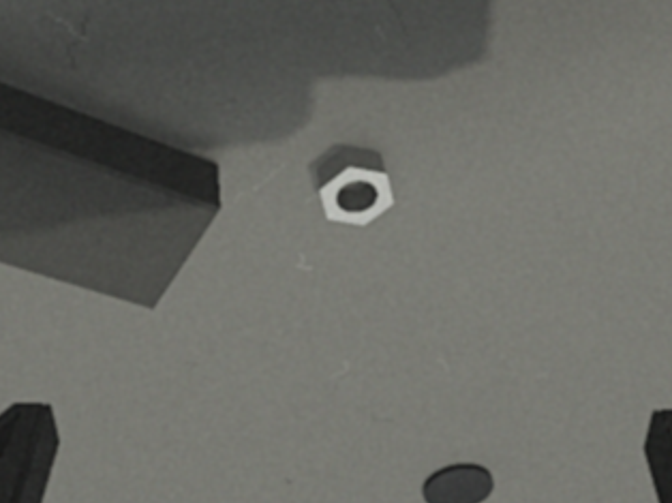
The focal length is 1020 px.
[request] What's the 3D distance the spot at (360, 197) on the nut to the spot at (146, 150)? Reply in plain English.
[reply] Straight-line distance, the spot at (360, 197) on the nut to the spot at (146, 150): 43 mm.
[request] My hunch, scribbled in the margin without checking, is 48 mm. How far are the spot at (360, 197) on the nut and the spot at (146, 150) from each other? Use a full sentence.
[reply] Going straight from the spot at (360, 197) on the nut to the spot at (146, 150) covers 43 mm.
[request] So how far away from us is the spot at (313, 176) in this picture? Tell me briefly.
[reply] The camera depth at the spot at (313, 176) is 196 mm.
